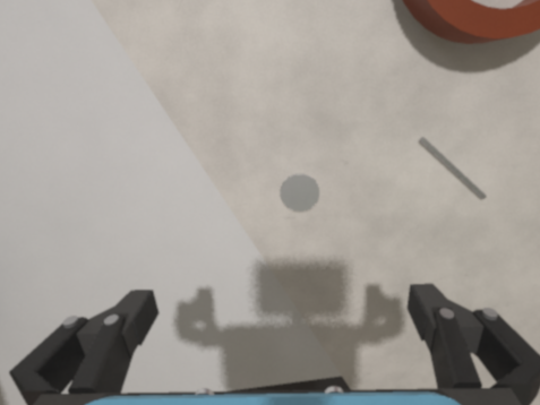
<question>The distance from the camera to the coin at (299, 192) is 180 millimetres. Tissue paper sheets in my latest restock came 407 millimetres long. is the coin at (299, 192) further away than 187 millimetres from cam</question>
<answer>No.</answer>
